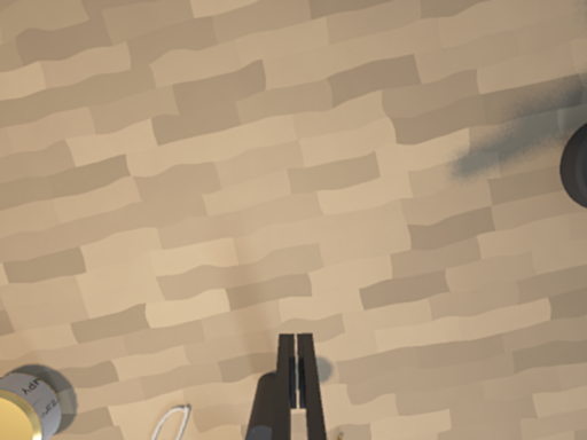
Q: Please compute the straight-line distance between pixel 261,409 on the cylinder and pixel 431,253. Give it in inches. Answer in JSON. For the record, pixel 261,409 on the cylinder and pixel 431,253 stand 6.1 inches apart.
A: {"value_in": 6.1}
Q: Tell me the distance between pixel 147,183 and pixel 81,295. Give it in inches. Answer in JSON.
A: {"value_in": 3.9}
